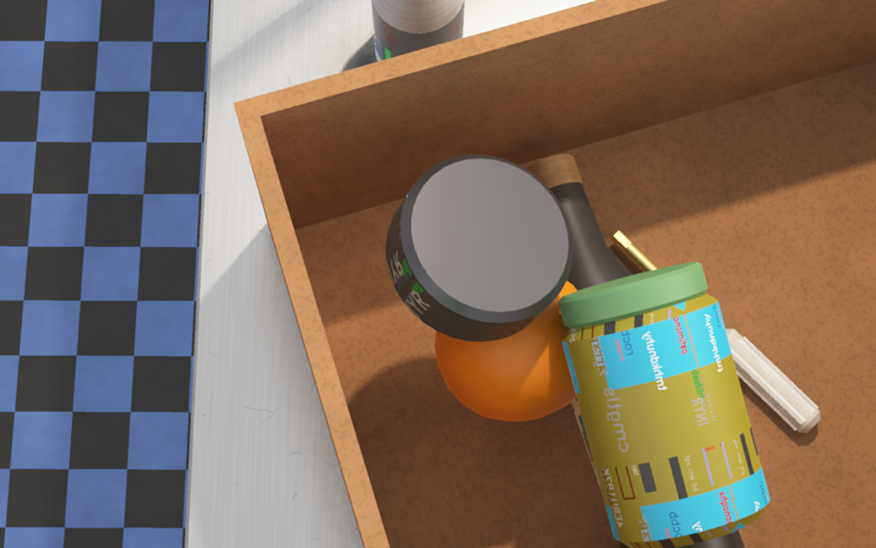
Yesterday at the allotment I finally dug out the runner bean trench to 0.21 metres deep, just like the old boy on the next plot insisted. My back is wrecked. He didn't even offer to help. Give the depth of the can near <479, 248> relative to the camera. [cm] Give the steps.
Actual size ≈ 8.8 cm
Opposite edges: (413, 312), (543, 182)
Apparent size = √((543 − 413)² + (312 − 182)²) = 184 px
Focal length ≈ 1700 px
Distance = focal length × actual size ÷ apparent size = 1700 × 8.8 ÷ 184 = 81.3 cm
